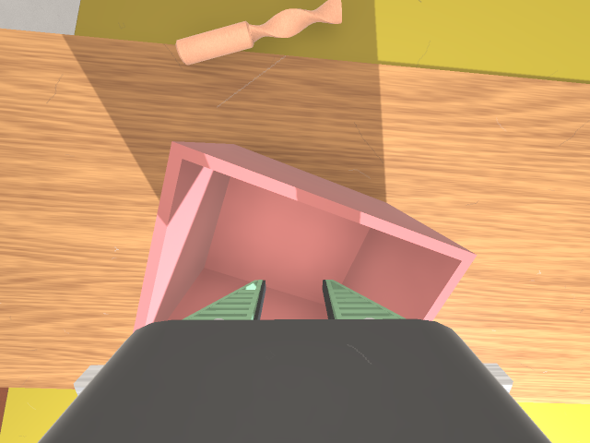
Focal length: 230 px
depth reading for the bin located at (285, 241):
18 centimetres
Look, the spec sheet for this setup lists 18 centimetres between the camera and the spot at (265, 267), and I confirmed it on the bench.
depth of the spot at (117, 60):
14 centimetres
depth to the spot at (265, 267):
18 centimetres
